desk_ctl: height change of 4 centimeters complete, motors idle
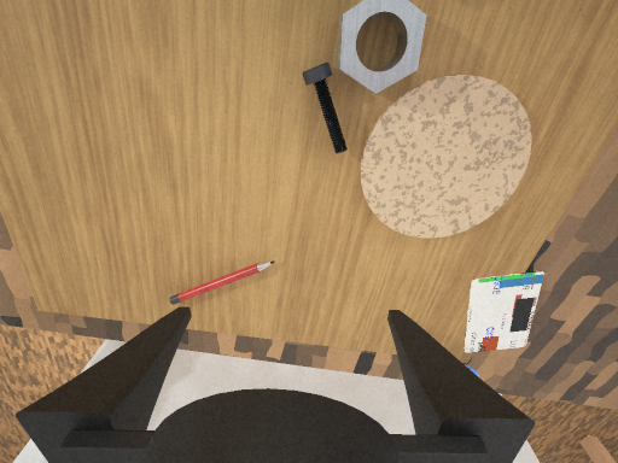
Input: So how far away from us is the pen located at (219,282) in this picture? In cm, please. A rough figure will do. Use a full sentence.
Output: The camera sees the pen located at (219,282) at a depth of 23 centimeters.
